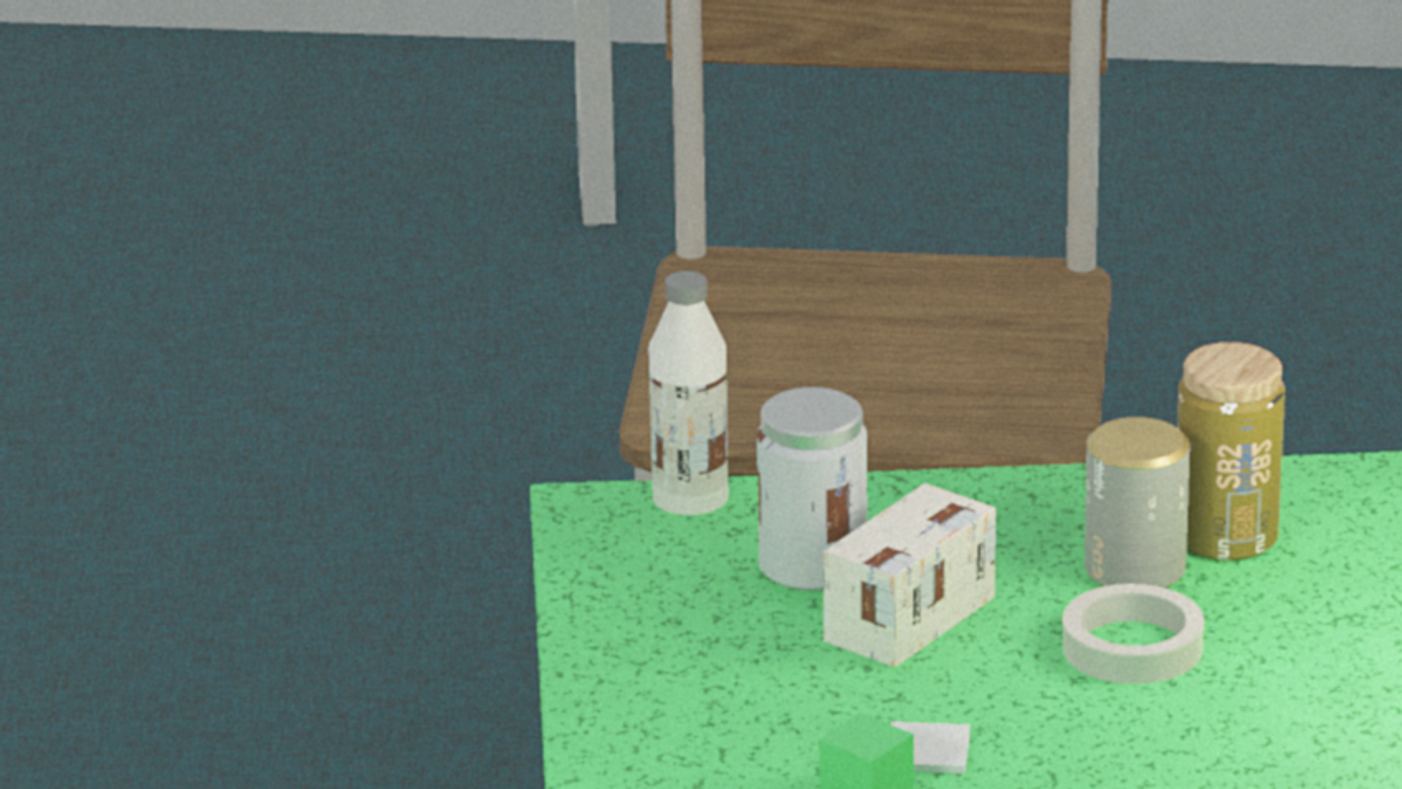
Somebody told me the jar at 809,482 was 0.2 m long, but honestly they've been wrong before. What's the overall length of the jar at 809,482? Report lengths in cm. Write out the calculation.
Depth ~ 406.7 cm
Opposite edges: (811, 387), (811, 589)
Size in pixels = 589 - 387 = 202 px
Focal length ~ 5630 px
Real size = depth * size in pixels / focal length = 406.7 * 202 / 5630 = 14.6 cm
